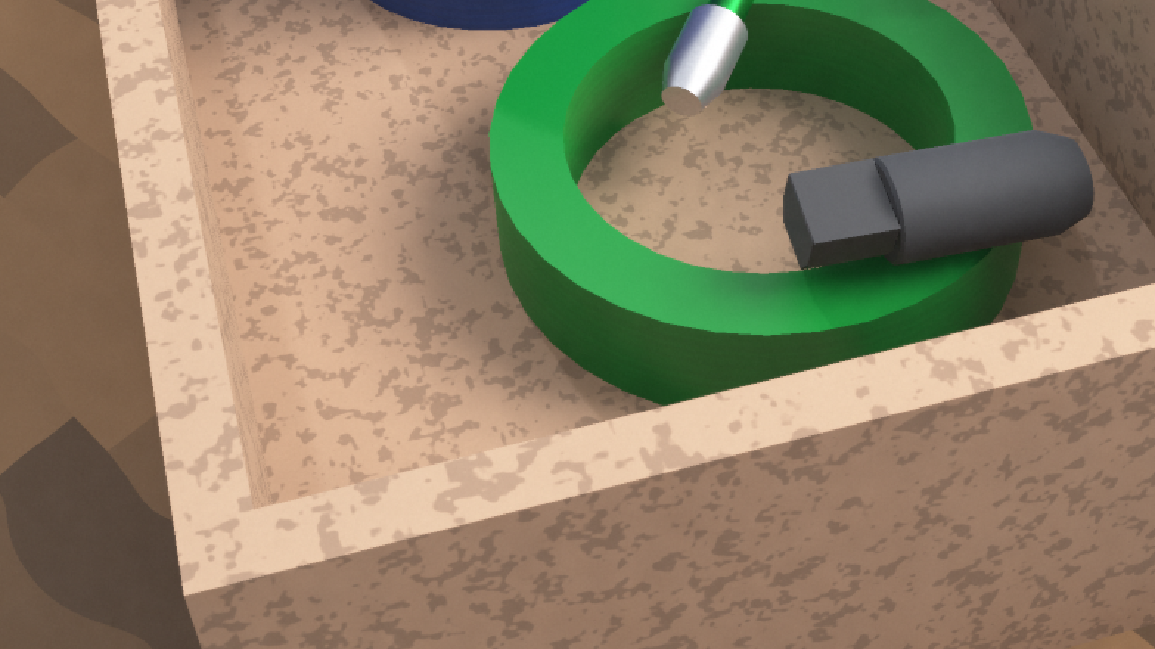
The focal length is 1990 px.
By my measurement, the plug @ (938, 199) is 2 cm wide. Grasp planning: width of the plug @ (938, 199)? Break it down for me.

Real span ≈ 2.0 cm, as given
Answer: 2.0 cm
